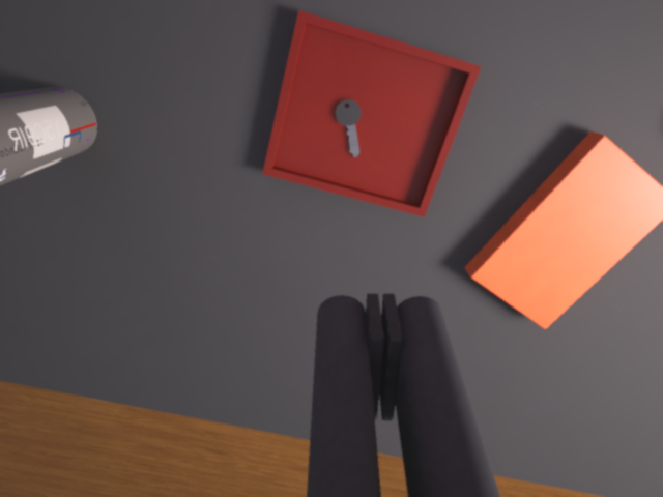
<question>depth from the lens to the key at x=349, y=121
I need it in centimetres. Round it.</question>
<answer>37</answer>
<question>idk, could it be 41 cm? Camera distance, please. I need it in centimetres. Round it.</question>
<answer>37</answer>
